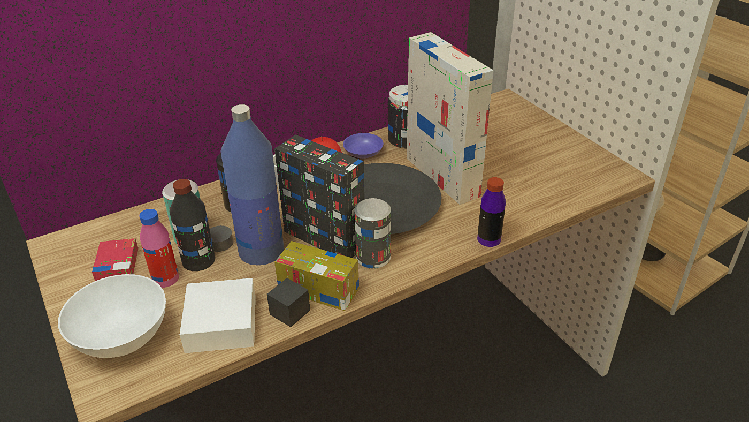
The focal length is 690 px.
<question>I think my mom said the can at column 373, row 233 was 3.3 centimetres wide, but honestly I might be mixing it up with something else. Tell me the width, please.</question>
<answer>around 6.4 centimetres</answer>
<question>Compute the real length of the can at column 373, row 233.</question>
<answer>around 13.3 centimetres</answer>
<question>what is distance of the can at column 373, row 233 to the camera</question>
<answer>around 123.6 centimetres</answer>
